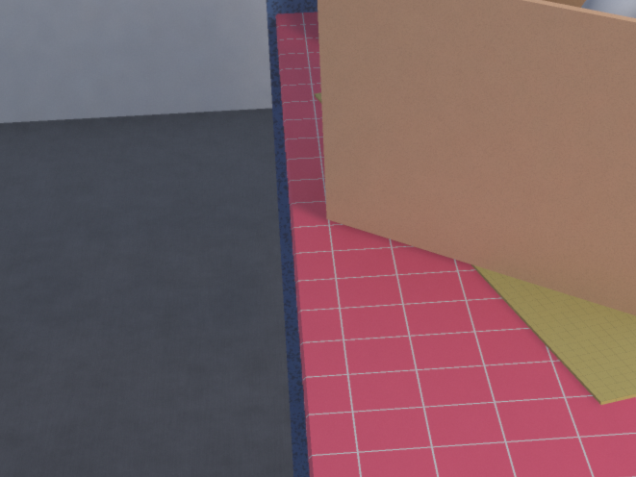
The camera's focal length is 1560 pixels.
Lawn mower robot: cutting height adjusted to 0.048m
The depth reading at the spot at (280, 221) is 1.895m.
